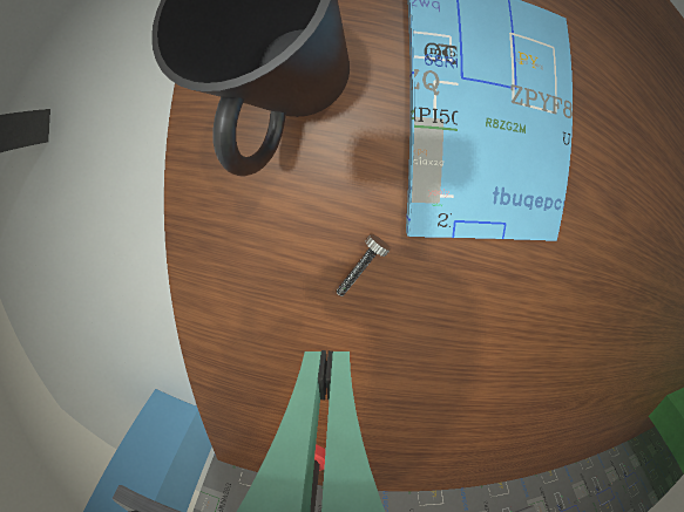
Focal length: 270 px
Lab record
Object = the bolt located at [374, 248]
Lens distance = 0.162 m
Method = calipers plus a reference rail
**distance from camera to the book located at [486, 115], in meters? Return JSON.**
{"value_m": 0.129}

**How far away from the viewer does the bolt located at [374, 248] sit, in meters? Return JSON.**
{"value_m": 0.162}

